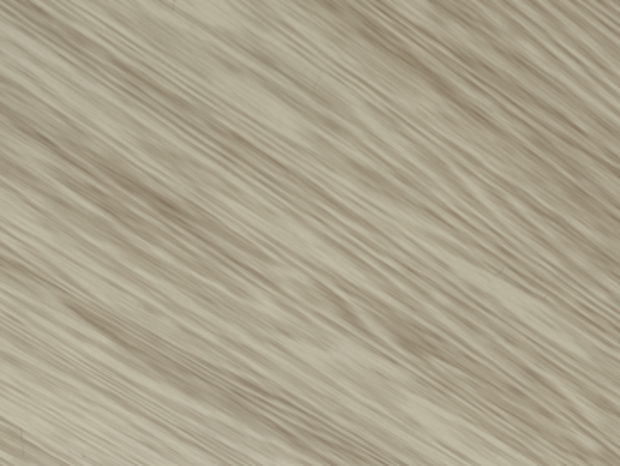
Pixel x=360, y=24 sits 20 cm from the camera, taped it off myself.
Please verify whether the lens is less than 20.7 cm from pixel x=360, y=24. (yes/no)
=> yes
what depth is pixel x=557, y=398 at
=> It's 23.1 cm away.
